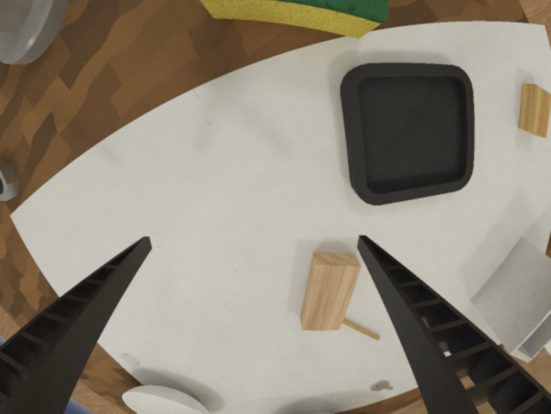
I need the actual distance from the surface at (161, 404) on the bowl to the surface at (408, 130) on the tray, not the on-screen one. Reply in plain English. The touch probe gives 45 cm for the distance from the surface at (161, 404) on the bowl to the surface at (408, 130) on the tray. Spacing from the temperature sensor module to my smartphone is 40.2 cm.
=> Straight line: 45 cm.
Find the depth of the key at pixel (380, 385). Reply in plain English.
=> Depth: 25.2 cm.
